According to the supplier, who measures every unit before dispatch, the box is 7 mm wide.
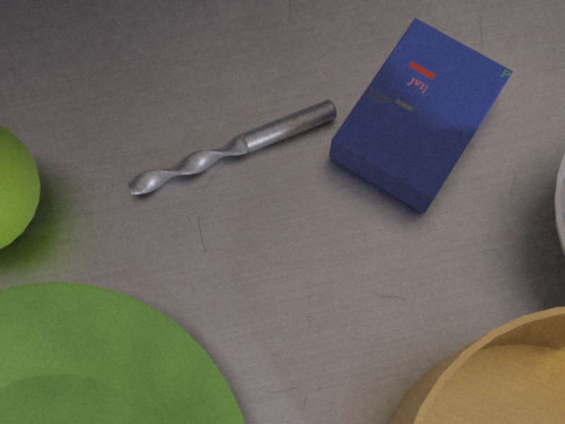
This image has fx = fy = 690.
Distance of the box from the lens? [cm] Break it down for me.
7 mm can't be right, so I'll go by the picture.
Actual span: about 6.5 cm
Opposite edges: (370, 82), (468, 143)
Apparent span = sqrt((468 - 370)^2 + (143 - 82)^2) = 115 px
Distance = focal length * actual span / apparent span = 690 * 6.5 / 115 = 39.0 cm
